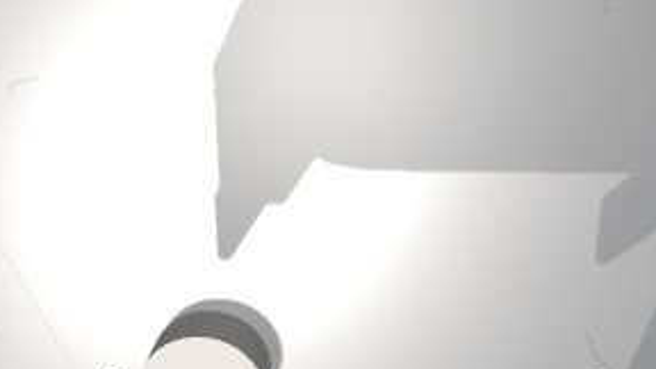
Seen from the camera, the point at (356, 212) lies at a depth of 7.6 inches.
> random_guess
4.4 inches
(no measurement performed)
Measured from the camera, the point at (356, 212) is 7.6 inches away.
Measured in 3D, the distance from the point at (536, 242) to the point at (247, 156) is 3.3 inches.
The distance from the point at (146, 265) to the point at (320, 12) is 3.4 inches.
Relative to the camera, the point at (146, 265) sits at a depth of 7.9 inches.
